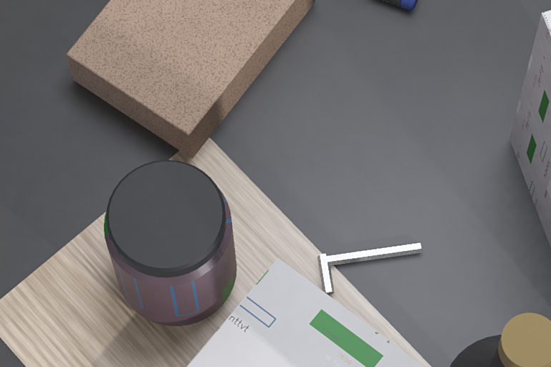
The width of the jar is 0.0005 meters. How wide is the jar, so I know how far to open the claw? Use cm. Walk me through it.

0.0005 meters can't be right, so I'll go by the picture.
Depth ≈ 123.0 cm
Endpoints: (108, 250), (232, 236)
Span in pixels = √((232 − 108)² + (250 − 236)²) = 125 px
Focal length ≈ 1890 px
Real span = depth × span in pixels / focal length = 123.0 × 125 / 1890 = 8.1 cm
